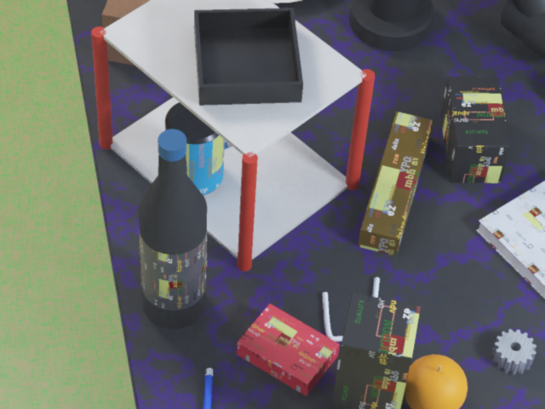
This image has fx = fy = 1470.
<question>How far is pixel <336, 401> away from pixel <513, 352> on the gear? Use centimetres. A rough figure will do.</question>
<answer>Roughly 25cm</answer>
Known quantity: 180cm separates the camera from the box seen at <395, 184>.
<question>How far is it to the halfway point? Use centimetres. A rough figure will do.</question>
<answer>90cm</answer>
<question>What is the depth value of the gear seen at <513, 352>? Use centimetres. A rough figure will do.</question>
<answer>Roughly 167cm</answer>
